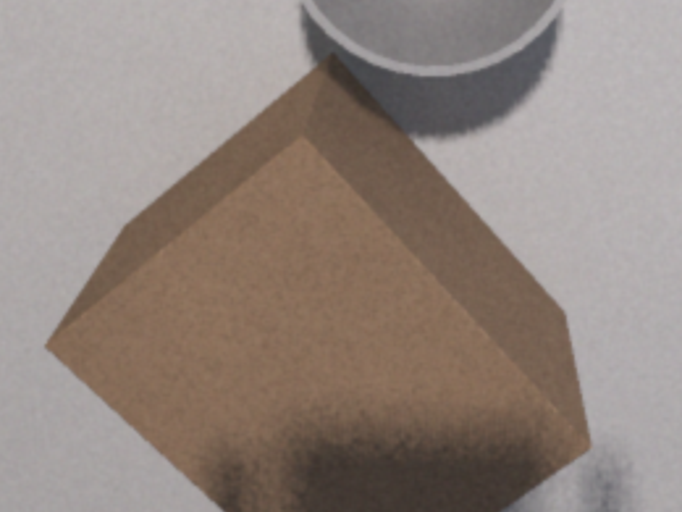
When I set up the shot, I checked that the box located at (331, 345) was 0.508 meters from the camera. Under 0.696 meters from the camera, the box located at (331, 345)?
Yes.

